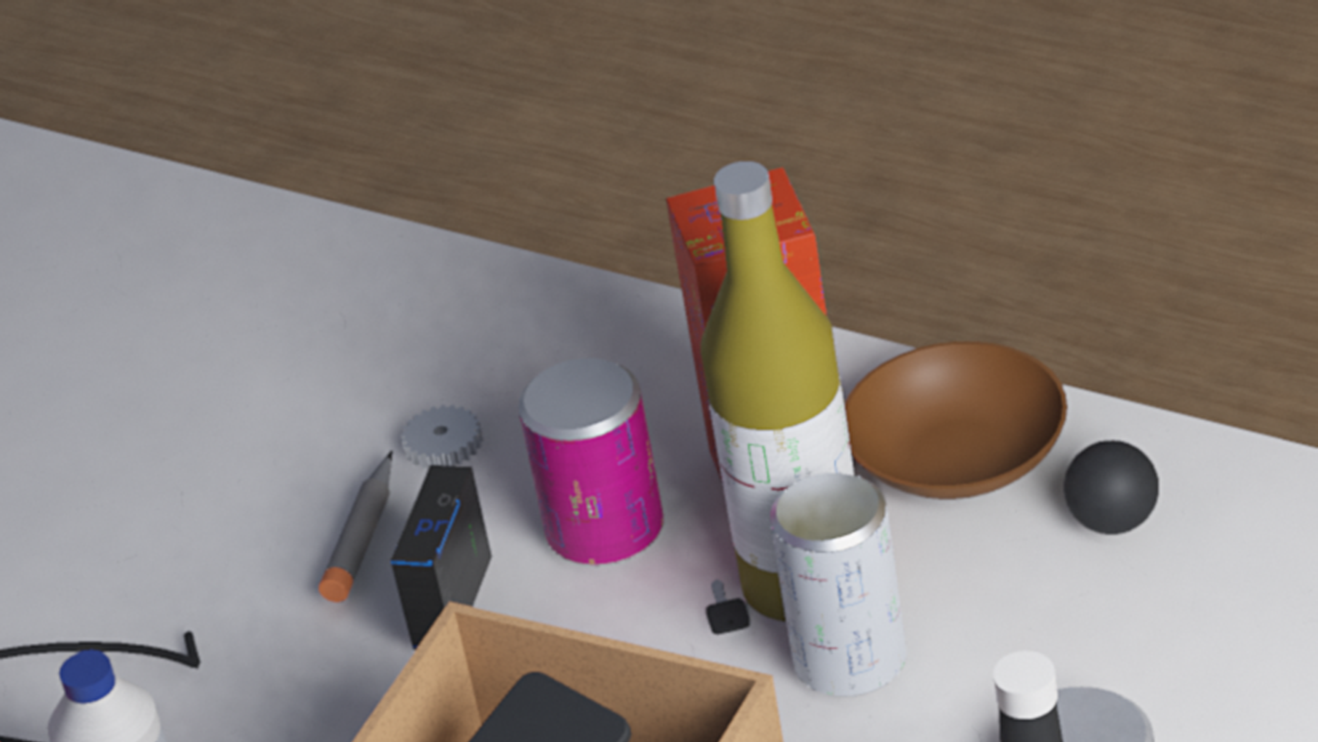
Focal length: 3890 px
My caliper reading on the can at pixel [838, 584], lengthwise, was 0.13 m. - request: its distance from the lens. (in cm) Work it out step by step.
Actual size = 13.0 cm, as given
Endpoints: (822, 475), (856, 693)
Size in the image = sqrt((856 - 822)^2 + (693 - 475)^2) = 221 px
Distance = focal length * actual size / size in the image = 3890 * 13.0 / 221 = 228.8 cm
